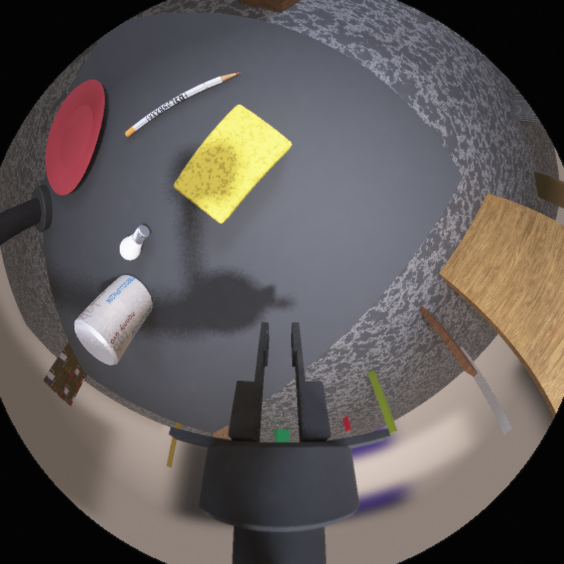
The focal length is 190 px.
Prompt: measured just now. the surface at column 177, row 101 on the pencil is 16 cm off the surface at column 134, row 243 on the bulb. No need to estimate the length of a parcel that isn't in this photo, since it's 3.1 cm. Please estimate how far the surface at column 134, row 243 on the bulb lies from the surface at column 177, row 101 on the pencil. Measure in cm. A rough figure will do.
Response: The answer is 16 cm.

